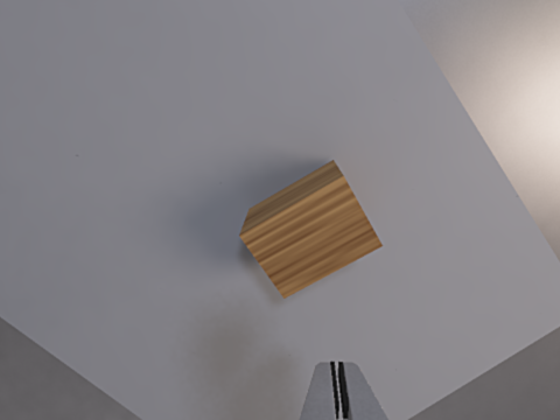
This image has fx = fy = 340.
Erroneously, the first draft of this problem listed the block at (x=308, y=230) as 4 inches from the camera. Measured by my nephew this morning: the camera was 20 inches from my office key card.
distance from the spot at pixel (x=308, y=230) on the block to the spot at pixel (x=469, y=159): 4 inches.
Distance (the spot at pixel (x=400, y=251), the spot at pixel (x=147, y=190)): 5 inches.
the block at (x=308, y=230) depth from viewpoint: 6 inches.
